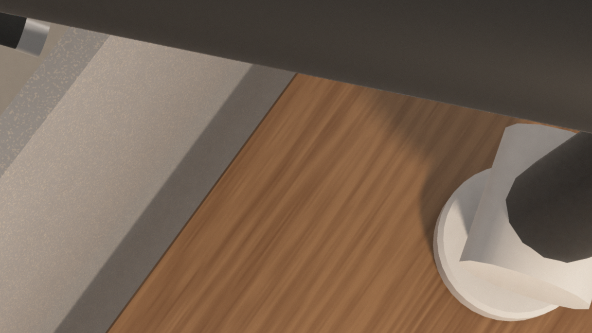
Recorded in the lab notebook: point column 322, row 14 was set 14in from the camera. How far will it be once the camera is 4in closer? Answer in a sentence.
That comes to 10in.
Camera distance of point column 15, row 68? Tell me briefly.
55.8in from the camera.
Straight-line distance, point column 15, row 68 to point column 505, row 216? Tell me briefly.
37.1in
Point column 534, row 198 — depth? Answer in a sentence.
The camera is 21.1in from point column 534, row 198.
